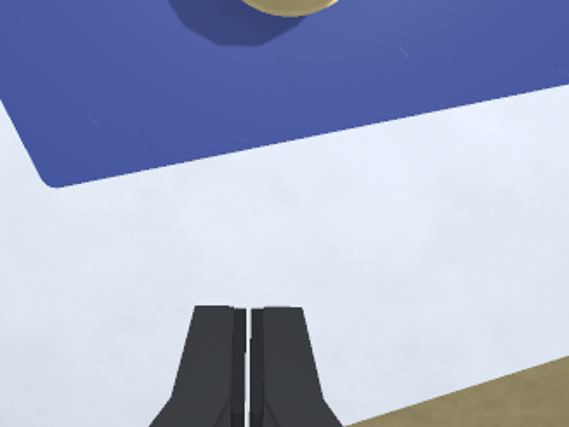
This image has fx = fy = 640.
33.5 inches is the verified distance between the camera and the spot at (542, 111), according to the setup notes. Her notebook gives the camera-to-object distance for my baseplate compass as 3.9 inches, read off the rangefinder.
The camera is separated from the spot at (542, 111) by 33.5 inches.
